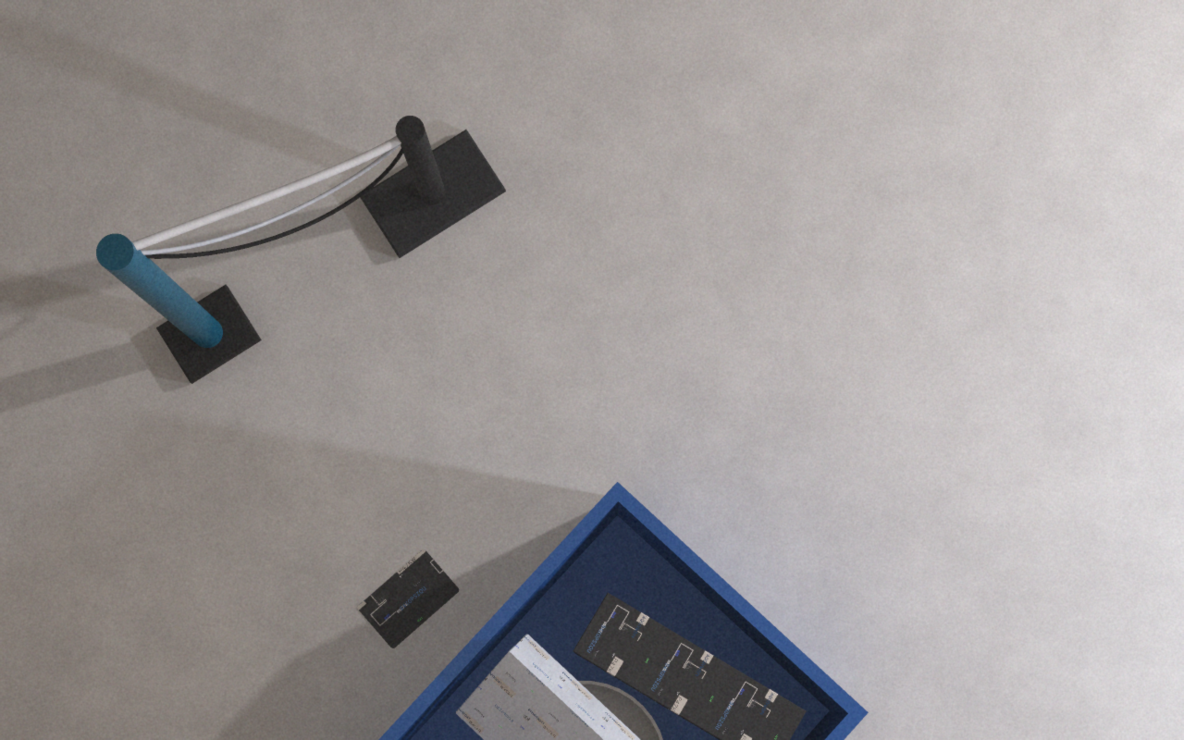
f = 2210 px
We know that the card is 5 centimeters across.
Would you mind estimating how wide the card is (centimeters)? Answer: 5 centimeters
